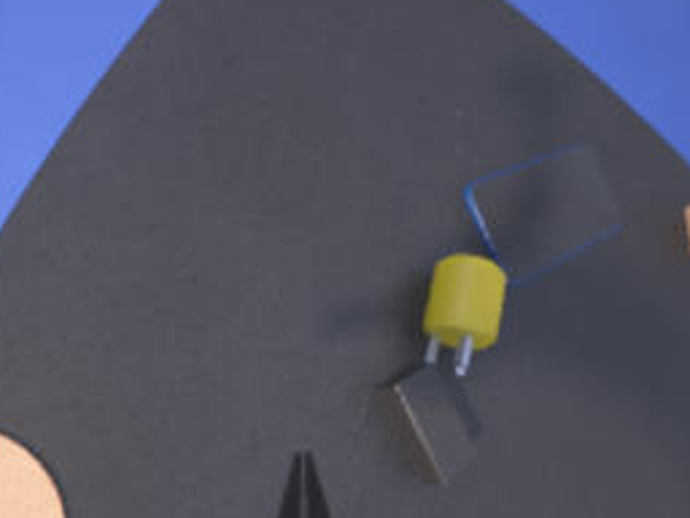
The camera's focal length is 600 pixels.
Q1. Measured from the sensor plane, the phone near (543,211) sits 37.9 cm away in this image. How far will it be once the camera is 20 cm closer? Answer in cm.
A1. 17.9 cm

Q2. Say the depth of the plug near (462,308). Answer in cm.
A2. about 29.4 cm

